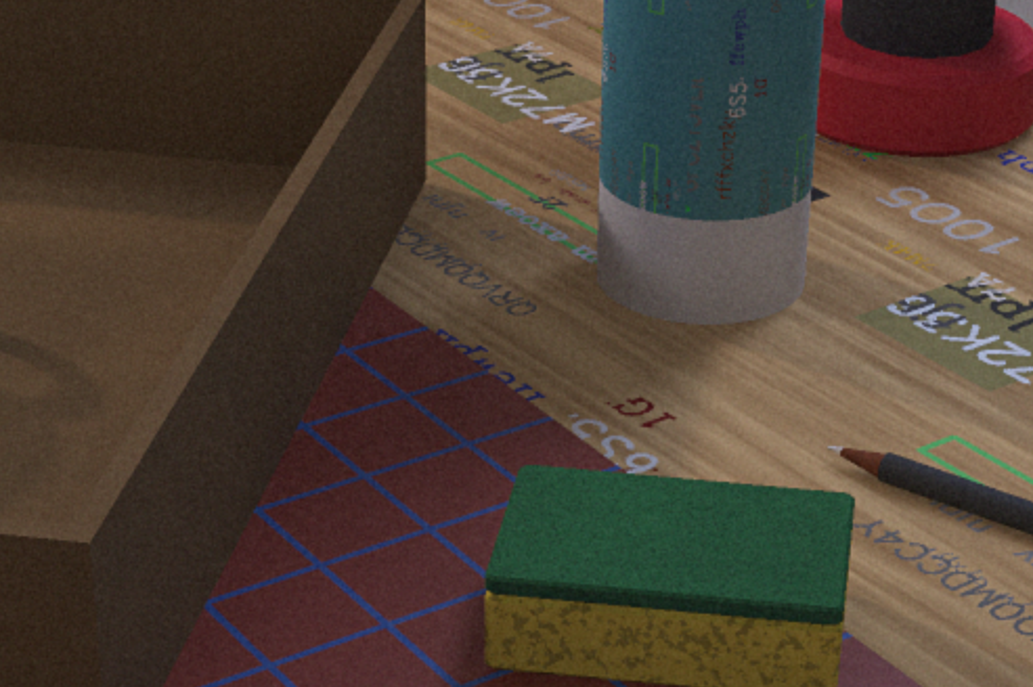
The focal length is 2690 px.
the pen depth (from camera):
828 millimetres.
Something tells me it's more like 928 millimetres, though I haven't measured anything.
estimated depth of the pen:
828 millimetres.
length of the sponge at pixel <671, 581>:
99 millimetres.
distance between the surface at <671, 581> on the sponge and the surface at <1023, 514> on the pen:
142 millimetres.
